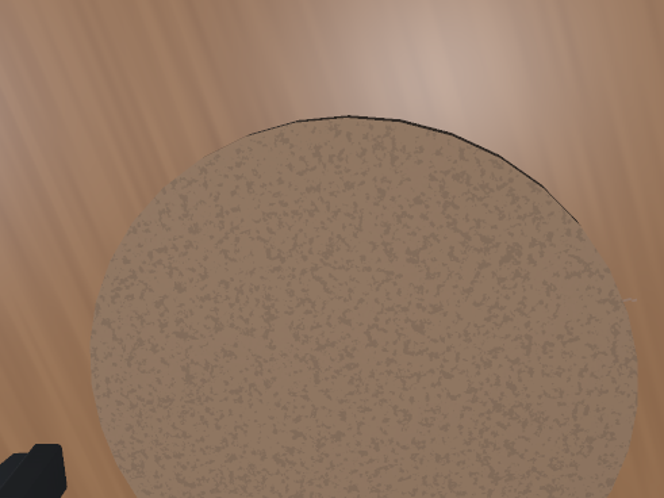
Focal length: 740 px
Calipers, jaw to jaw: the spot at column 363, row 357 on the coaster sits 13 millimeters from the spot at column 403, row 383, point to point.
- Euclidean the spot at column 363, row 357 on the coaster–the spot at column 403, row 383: 13 millimeters
